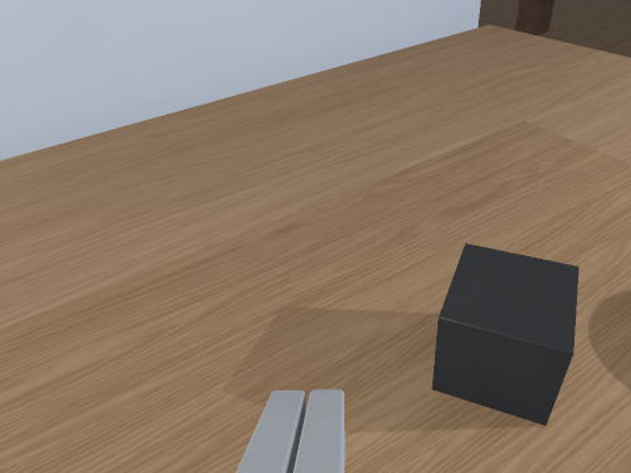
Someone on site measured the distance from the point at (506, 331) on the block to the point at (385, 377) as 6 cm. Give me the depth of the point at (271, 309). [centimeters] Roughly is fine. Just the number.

23

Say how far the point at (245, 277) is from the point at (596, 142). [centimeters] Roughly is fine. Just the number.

27

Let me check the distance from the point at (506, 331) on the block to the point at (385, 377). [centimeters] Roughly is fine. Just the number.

6

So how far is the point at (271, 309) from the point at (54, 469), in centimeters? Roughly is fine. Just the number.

10

